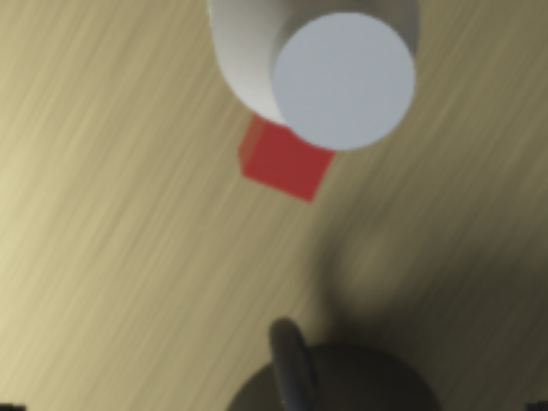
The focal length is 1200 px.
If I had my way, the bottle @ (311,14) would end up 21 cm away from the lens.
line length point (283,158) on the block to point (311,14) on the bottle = 14 cm
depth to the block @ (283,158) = 39 cm
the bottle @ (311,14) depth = 25 cm
